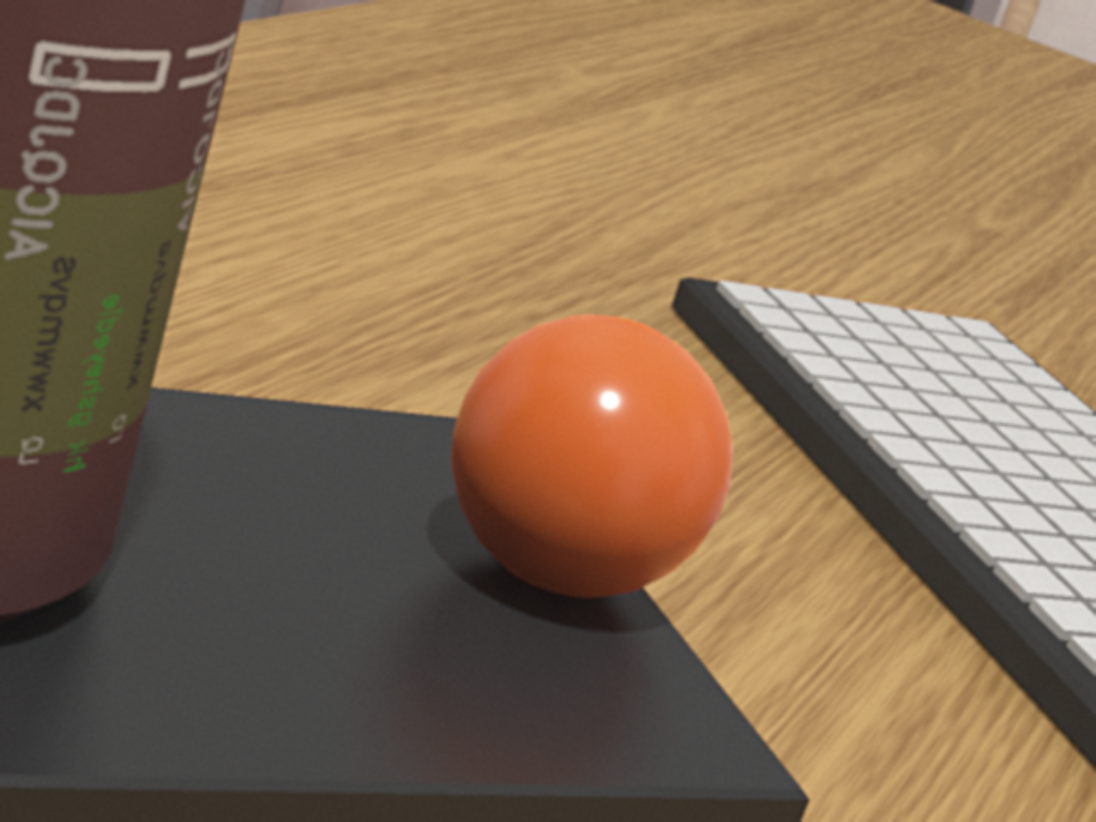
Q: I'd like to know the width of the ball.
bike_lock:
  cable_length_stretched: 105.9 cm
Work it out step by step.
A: Depth ≈ 33.9 cm
Edge pixels: (493, 357), (691, 555)
Apparent size = sqrt((691 - 493)^2 + (555 - 357)^2) = 280 px
Focal length ≈ 2280 px
True size = depth * apparent size / focal length = 33.9 * 280 / 2280 = 4.2 cm
